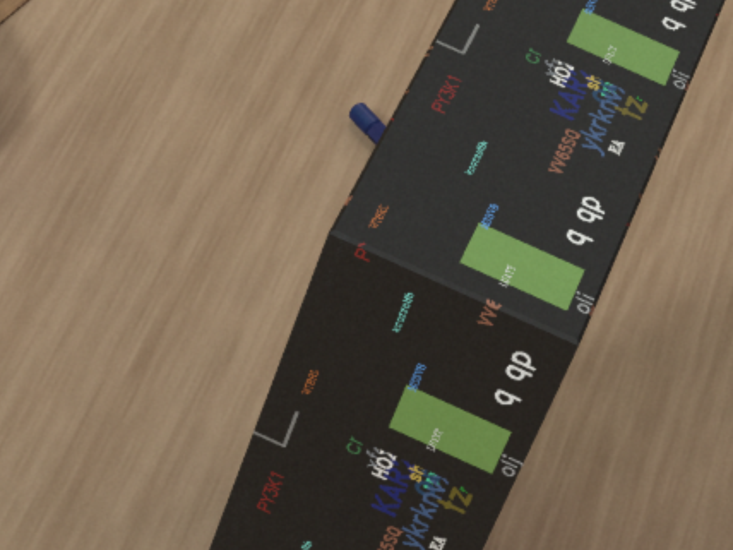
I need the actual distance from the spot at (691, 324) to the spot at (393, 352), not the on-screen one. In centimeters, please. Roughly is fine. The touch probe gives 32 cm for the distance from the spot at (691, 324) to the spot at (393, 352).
32 cm
